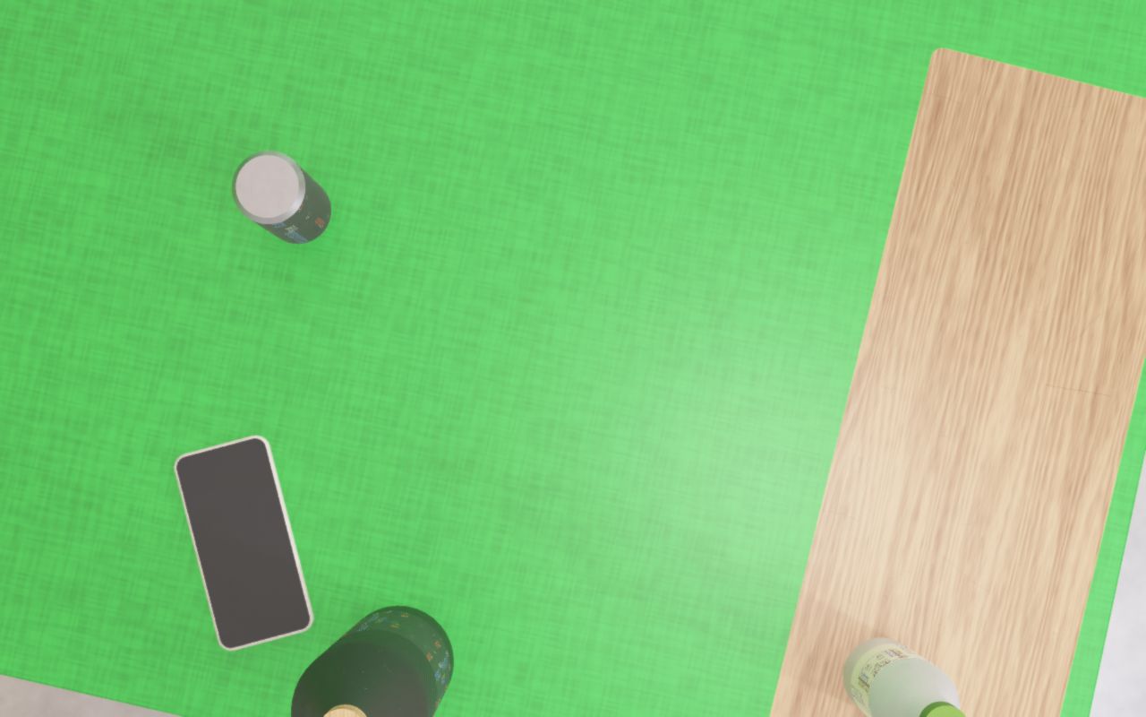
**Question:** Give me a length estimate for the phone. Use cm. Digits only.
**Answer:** 15.8

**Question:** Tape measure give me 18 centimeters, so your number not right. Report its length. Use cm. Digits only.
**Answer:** 18

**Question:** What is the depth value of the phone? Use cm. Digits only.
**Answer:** 147.9

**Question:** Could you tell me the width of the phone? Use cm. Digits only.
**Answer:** 8.8

